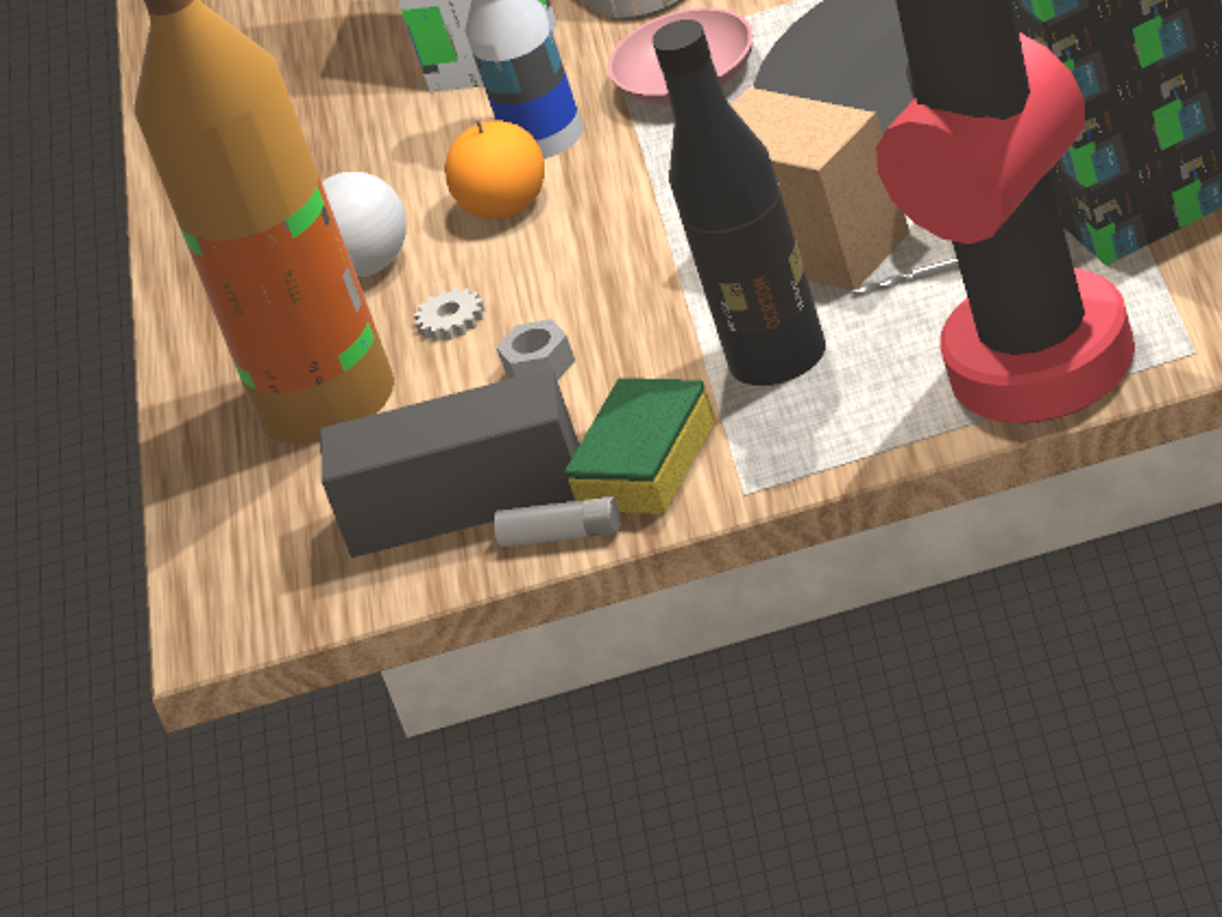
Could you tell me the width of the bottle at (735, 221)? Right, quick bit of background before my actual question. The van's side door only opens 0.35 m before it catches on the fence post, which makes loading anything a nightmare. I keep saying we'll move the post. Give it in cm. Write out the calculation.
Depth: about 267.2 cm
Endpoints: (680, 217), (777, 186)
Size in pixels = sqrt((777 - 680)^2 + (217 - 186)^2) = 102 px
Focal length: about 4650 px
True size = depth * size in pixels / focal length = 267.2 * 102 / 4650 = 5.9 cm
